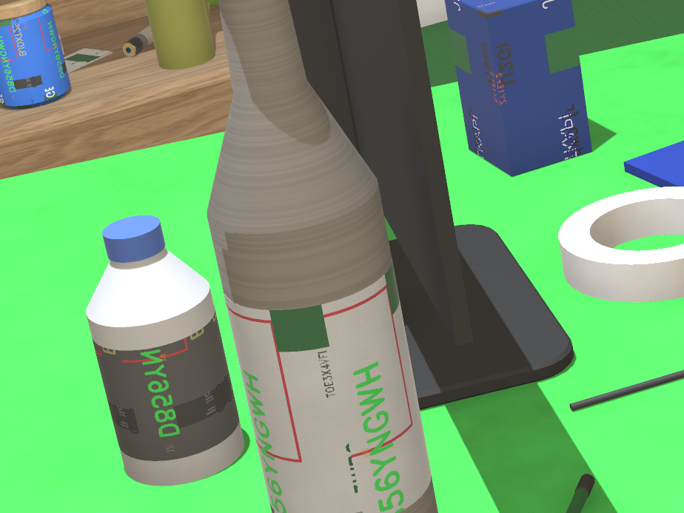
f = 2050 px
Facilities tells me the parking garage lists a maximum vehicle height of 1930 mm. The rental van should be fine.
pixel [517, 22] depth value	1347 mm.
